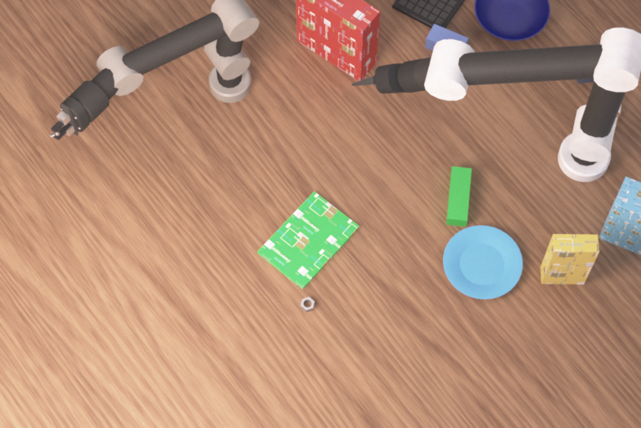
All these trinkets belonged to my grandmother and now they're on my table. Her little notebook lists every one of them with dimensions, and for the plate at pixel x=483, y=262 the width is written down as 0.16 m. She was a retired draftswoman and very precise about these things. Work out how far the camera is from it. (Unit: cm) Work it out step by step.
True size = 16.0 cm (as stated)
Endpoints: (443, 262), (522, 262)
Size in pixels = 522 − 443 = 79 px
Focal length ≈ 1370 px
Depth = focal length × true size ÷ size in pixels = 1370 × 16.0 ÷ 79 = 277.5 cm
